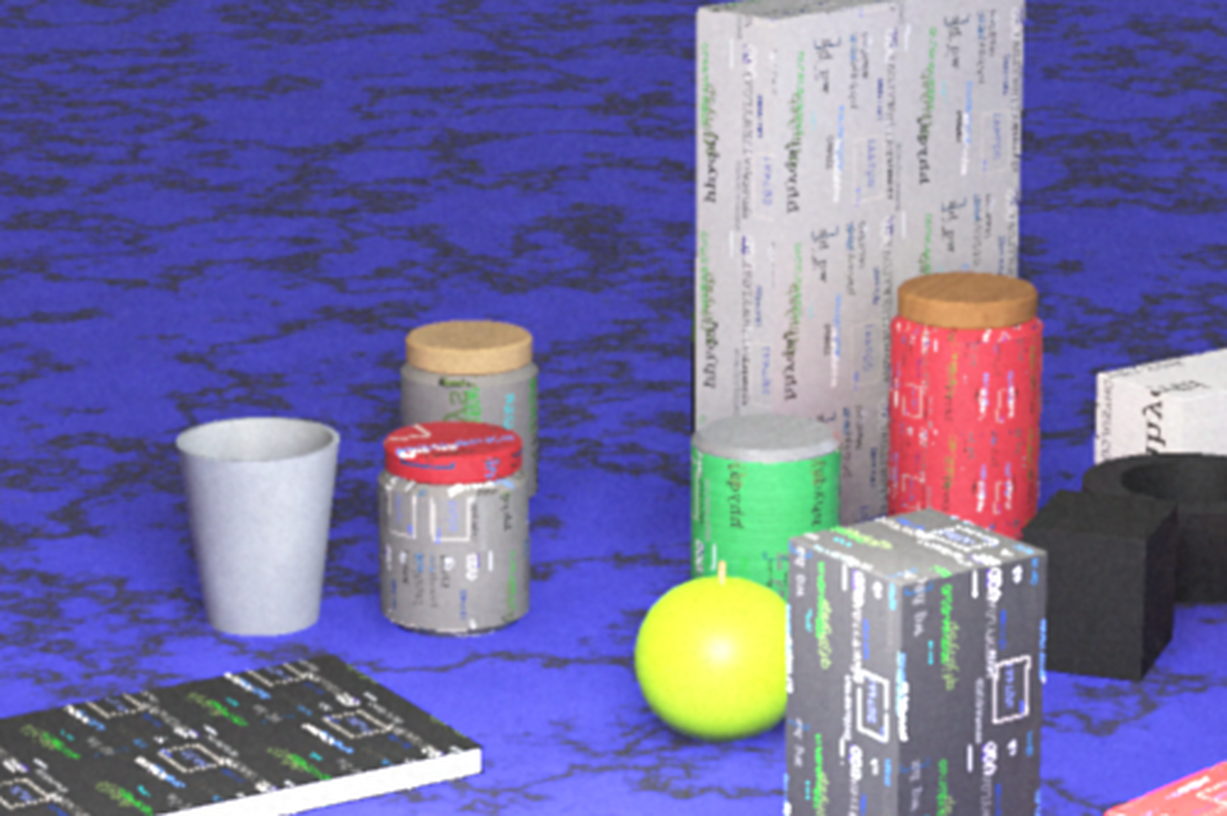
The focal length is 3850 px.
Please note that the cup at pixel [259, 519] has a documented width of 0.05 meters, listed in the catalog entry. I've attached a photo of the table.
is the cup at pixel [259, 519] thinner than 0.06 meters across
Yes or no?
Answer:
yes
